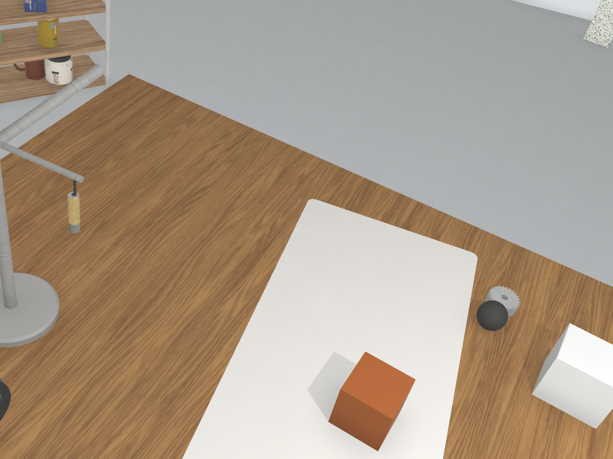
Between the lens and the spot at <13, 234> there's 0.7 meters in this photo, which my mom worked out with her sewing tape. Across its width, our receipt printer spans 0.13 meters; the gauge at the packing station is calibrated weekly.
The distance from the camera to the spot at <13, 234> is 0.7 meters.
